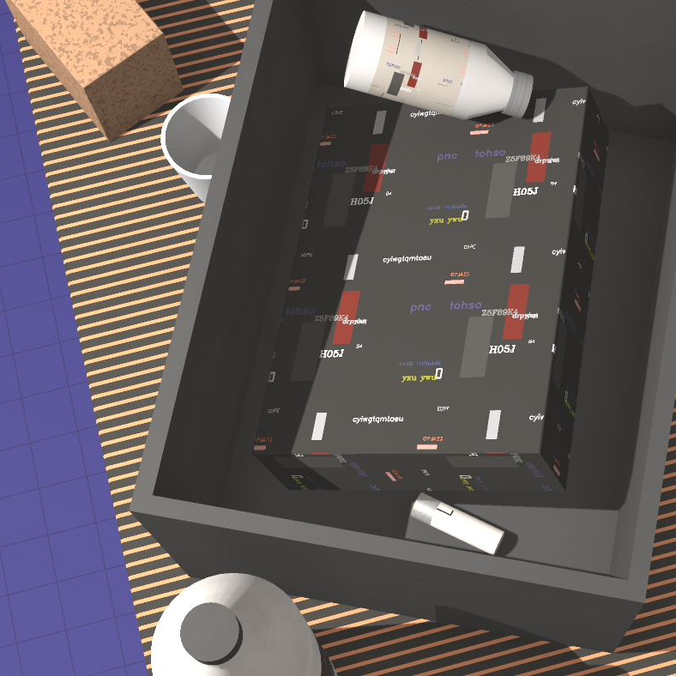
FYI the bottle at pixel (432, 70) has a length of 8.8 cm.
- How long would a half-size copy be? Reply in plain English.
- That would be 4.4 cm.
